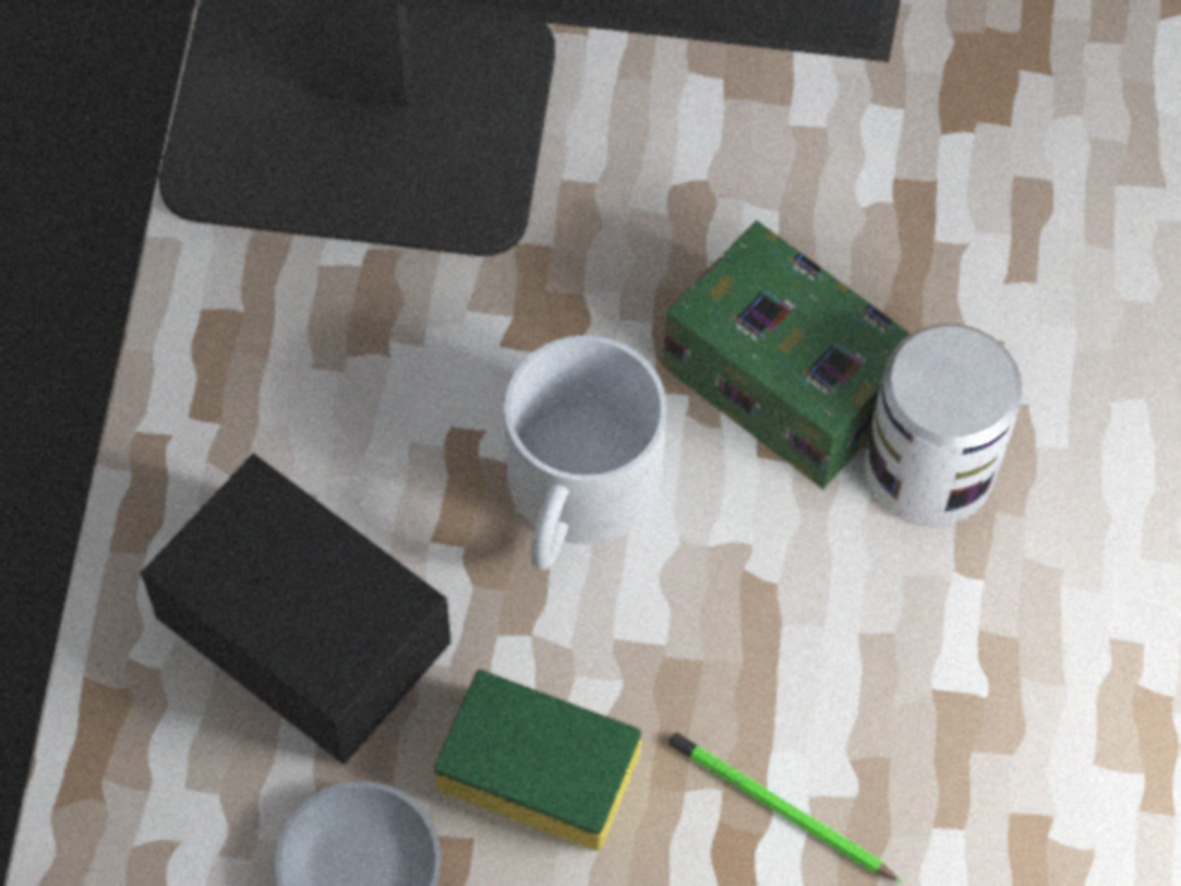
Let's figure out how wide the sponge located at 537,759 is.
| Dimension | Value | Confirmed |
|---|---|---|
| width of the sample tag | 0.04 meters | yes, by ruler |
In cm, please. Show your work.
Depth ≈ 146.8 cm
Edge pixels: (515, 818), (560, 699)
Apparent size = √((560 - 515)² + (818 - 699)²) = 127 px
Focal length ≈ 2780 px
Physical size = depth × apparent size / focal length = 146.8 × 127 / 2780 = 6.7 cm
